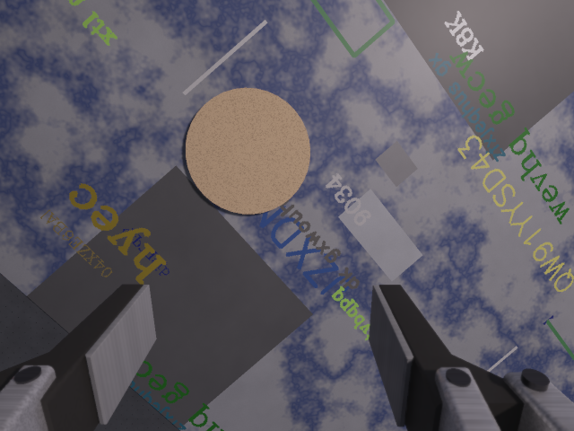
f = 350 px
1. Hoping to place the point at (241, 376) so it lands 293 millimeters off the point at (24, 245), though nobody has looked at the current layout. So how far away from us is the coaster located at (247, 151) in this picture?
258 millimeters
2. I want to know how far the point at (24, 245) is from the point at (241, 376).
194 millimeters
